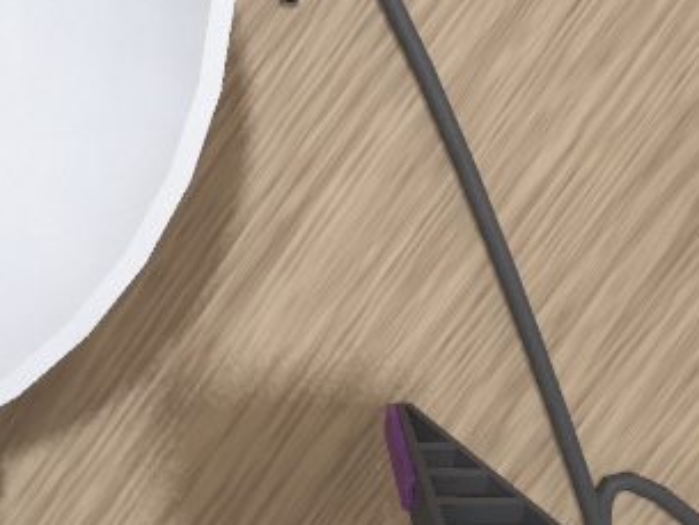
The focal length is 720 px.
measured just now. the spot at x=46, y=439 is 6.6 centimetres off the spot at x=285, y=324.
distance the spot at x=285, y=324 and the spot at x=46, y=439 6.6 centimetres
